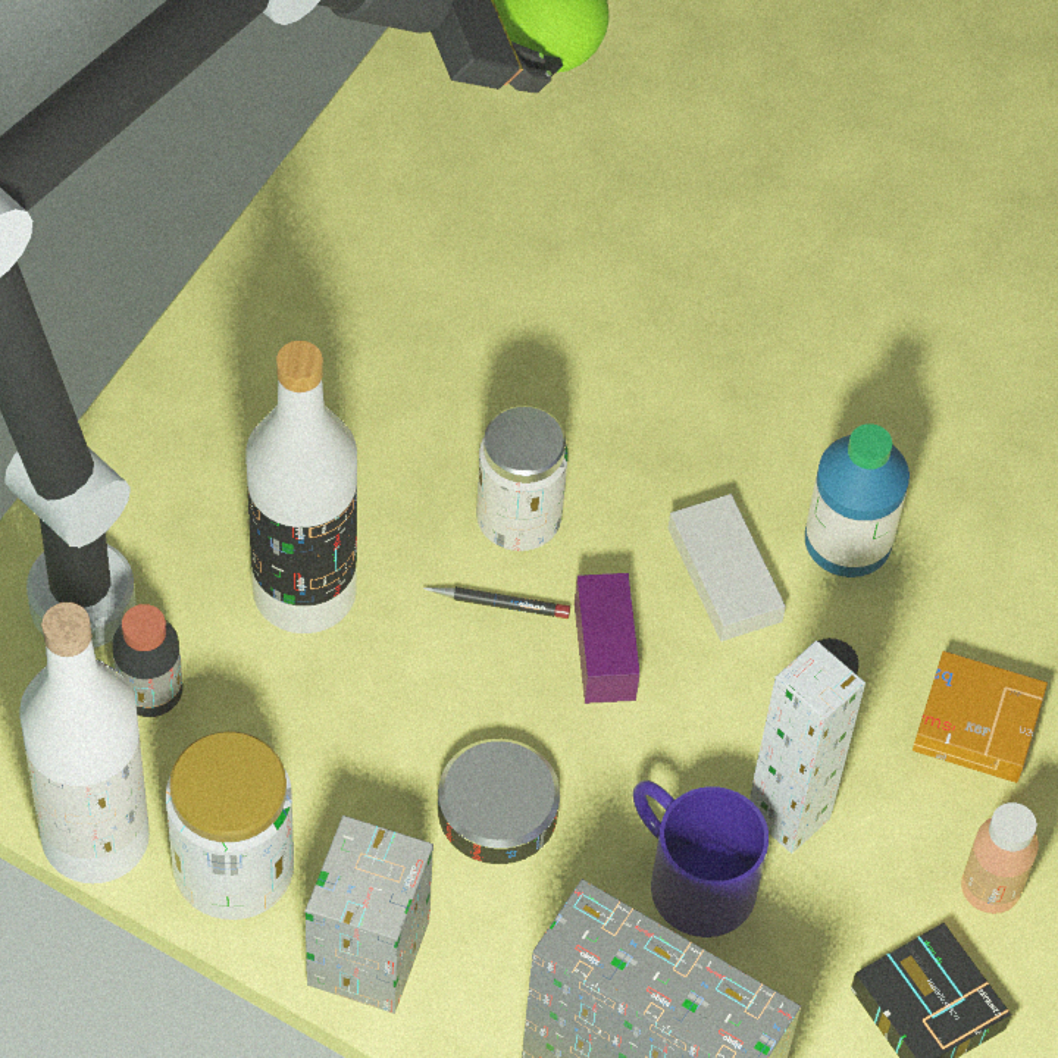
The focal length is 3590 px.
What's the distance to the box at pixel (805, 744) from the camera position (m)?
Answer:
2.38
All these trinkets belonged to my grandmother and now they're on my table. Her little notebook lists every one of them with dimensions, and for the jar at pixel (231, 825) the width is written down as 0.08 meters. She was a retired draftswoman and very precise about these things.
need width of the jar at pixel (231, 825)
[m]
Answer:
0.08
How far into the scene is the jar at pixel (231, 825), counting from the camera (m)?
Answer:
2.31
